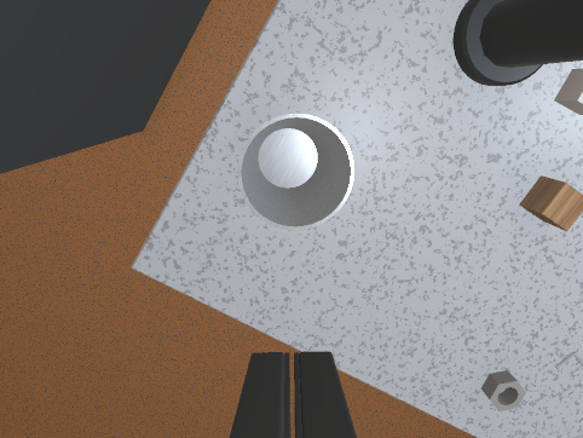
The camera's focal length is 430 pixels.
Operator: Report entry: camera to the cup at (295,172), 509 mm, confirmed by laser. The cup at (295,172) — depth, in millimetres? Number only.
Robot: 509
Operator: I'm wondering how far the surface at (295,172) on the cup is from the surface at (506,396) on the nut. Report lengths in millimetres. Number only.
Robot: 457
